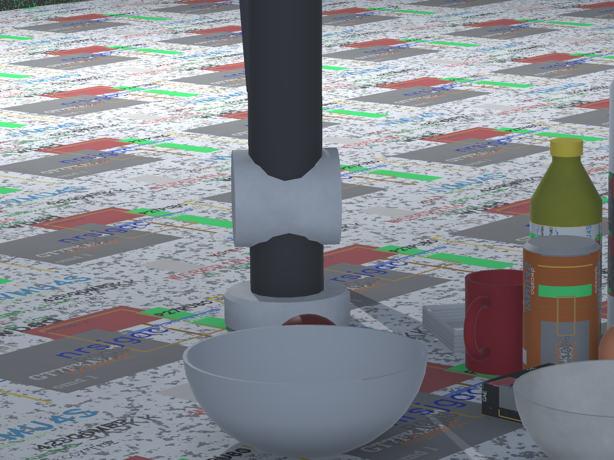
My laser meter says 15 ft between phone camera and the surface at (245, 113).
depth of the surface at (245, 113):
15 ft
